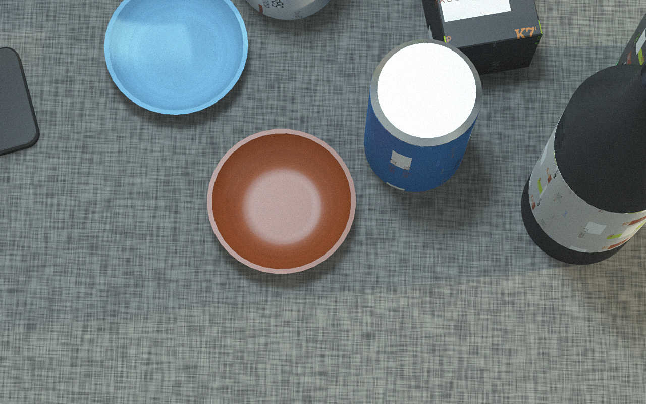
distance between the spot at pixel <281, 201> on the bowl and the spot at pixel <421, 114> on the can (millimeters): 147
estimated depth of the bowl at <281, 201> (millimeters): 1079
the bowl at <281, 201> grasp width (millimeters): 94
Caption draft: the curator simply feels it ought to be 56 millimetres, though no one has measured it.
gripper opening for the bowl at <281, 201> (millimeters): 94
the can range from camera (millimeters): 971
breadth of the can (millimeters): 63
